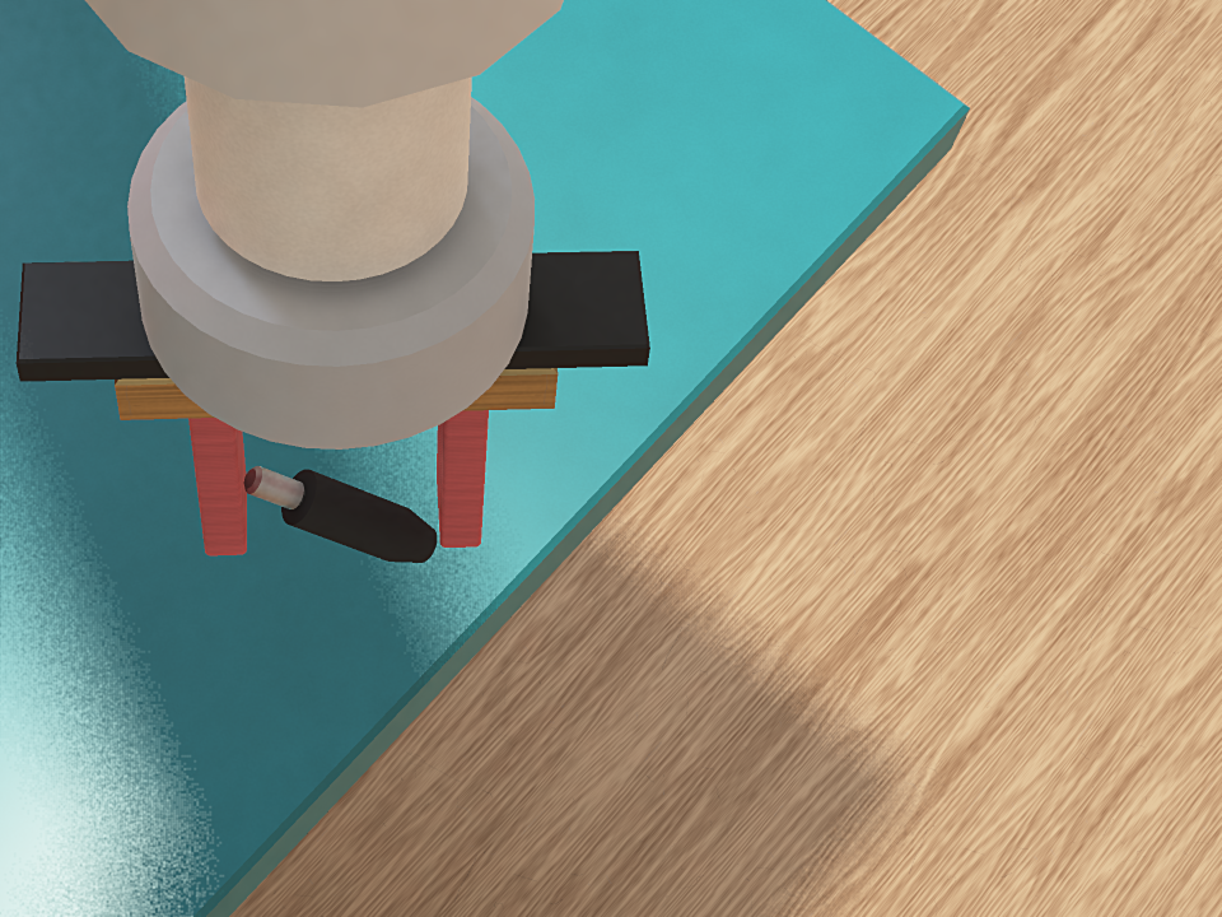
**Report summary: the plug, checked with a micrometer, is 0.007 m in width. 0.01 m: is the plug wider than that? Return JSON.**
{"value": false}

